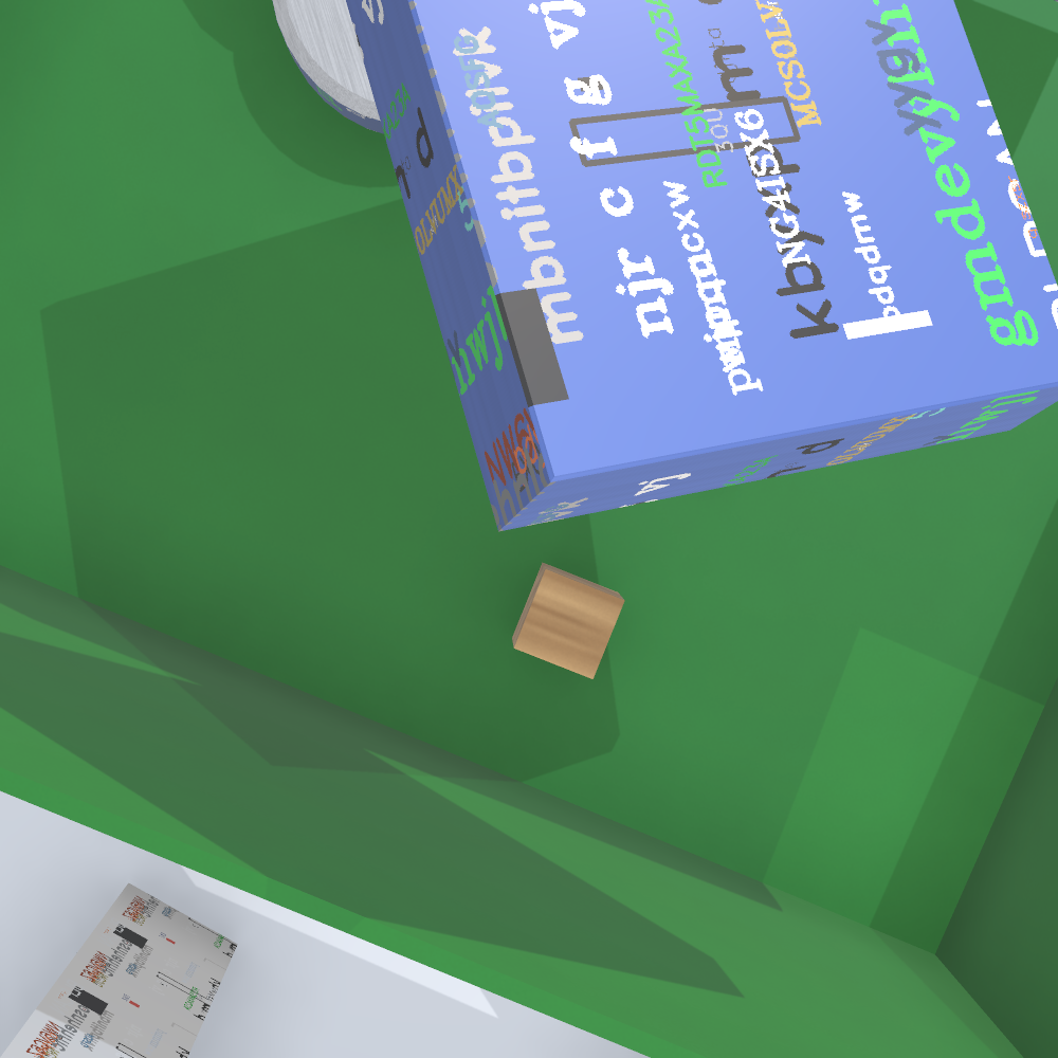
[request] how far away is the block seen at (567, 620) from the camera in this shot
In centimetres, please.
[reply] Looks like 56.4 cm.
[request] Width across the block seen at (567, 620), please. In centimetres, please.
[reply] Approximately 2.7 cm.
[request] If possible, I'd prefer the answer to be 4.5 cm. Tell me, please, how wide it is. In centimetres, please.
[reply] Maybe 2.7 cm.
